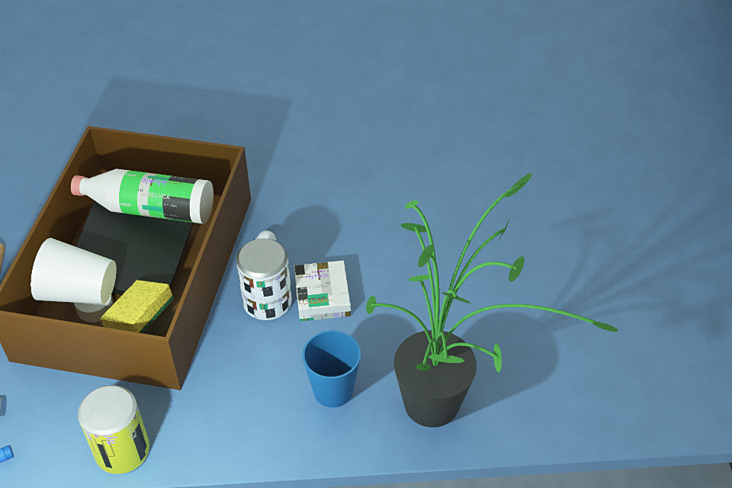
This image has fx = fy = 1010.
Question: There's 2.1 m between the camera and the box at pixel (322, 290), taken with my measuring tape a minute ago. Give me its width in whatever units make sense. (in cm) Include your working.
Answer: Depth = 210.0 cm (from the question)
Edge pixels: (296, 293), (347, 288)
Span in the image = √((347 - 296)² + (293 - 288)²) = 51 px
True span = depth × span in the image / focal length = 210.0 × 51 / 1010 = 10.6 cm
